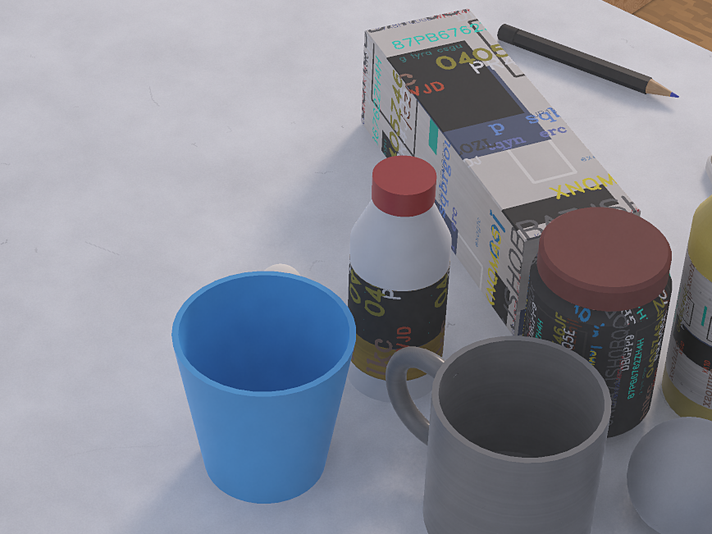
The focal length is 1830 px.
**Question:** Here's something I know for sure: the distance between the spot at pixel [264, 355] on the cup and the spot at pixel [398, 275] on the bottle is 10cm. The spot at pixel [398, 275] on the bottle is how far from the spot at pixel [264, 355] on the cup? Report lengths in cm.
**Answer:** 10

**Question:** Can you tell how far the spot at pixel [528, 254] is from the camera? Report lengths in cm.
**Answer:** 117

